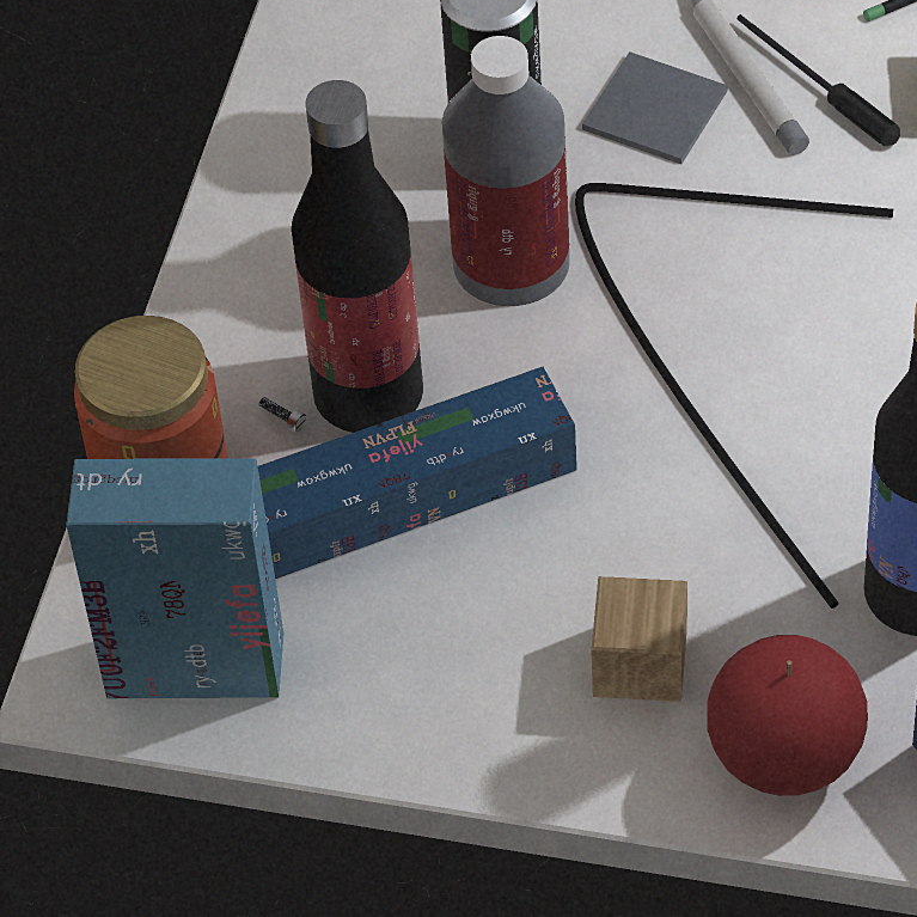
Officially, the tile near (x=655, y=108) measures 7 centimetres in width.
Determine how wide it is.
7 centimetres
